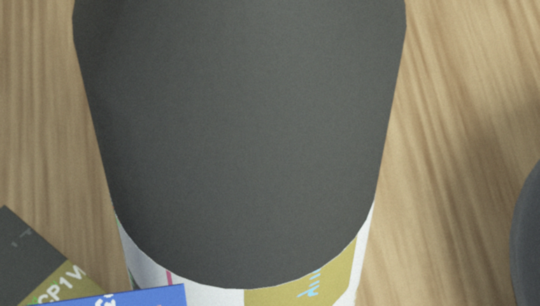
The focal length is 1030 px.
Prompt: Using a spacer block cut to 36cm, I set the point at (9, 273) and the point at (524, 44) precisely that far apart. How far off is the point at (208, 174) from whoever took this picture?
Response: 30.9cm.

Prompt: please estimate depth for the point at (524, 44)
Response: 67.7cm.

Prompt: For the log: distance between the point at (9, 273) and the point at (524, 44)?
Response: 36cm.

